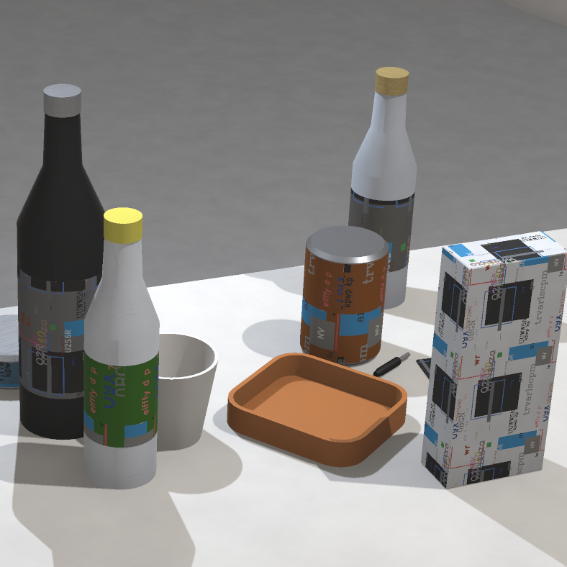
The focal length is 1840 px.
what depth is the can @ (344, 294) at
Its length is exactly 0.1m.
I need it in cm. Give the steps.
Actual span: about 10.0 cm (given)
Edge pixels: (337, 363), (349, 226)
Span in pixels = sqrt((349 - 337)^2 + (363 - 226)^2) = 138 px
Distance = focal length * actual span / span in pixels = 1840 * 10.0 / 138 = 133.3 cm
